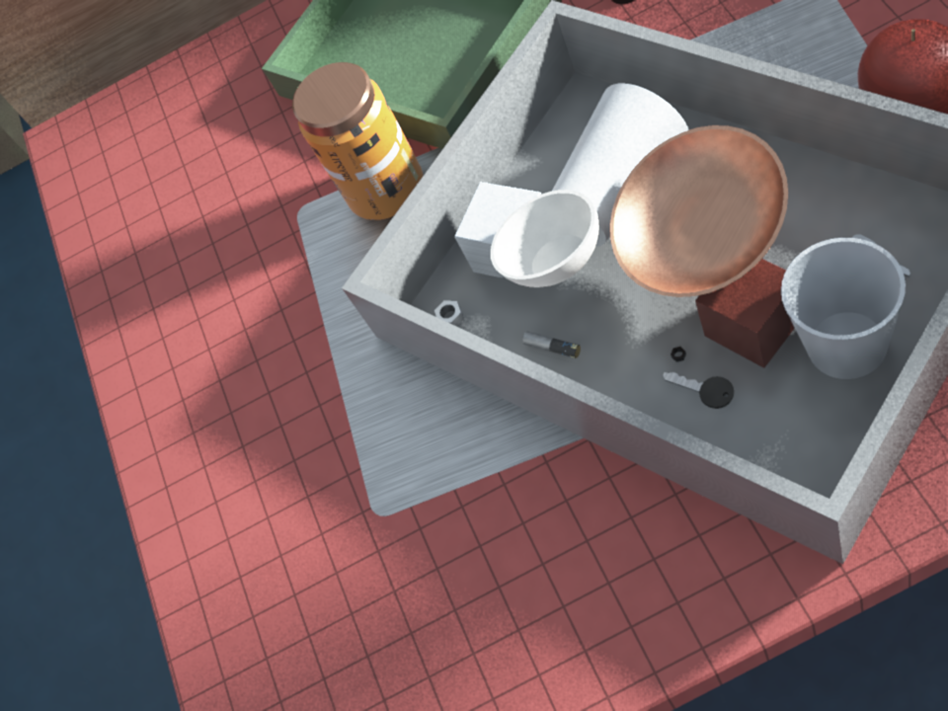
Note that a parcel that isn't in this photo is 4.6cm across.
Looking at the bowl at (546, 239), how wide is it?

approx. 8.2cm

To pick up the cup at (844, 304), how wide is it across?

approx. 7.6cm

